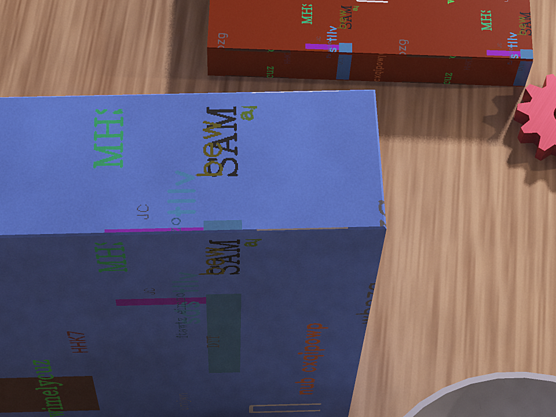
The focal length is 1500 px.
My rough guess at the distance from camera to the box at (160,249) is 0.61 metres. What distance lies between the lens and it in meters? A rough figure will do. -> Depth: 0.55 metres.
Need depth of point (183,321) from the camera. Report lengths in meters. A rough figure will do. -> Close to 0.61 metres.
